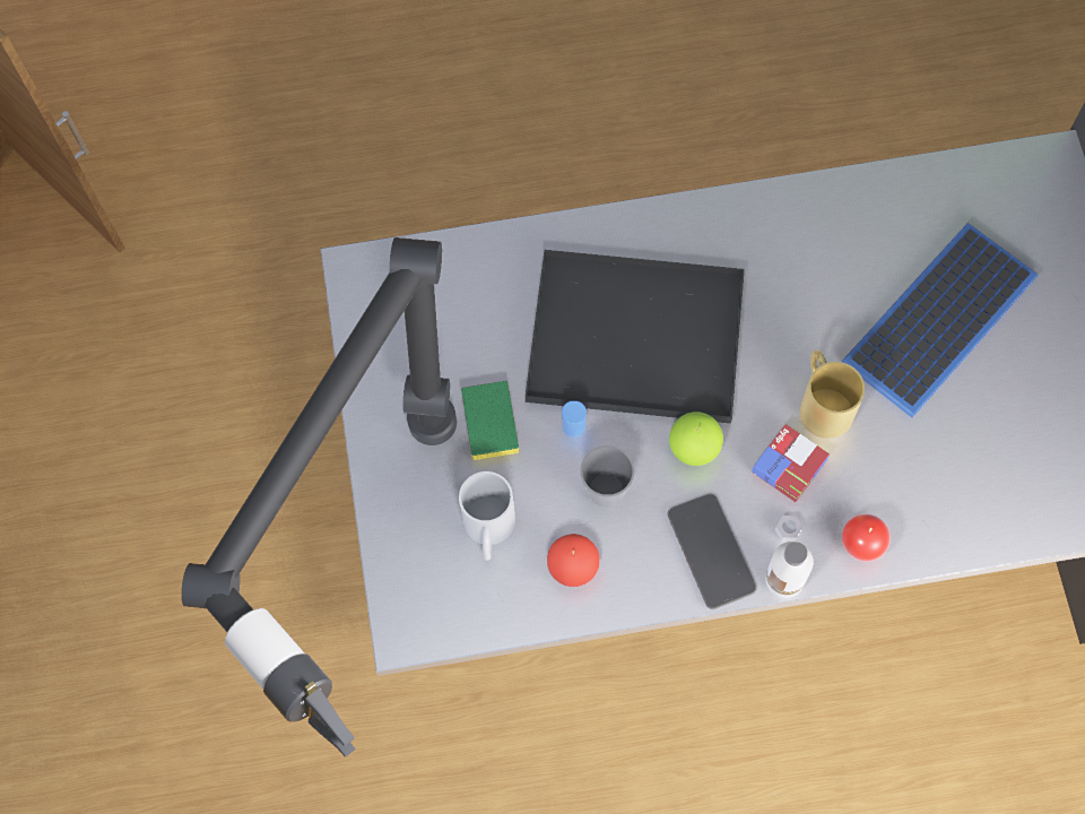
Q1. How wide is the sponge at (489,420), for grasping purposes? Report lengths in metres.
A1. 0.07 m.

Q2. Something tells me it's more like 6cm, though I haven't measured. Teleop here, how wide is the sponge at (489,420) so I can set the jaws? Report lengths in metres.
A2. 0.07 m.

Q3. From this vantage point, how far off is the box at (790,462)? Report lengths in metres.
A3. 2.35 m.

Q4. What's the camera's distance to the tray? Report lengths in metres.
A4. 2.45 m.

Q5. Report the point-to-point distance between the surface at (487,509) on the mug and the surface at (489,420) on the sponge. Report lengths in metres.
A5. 0.13 m.

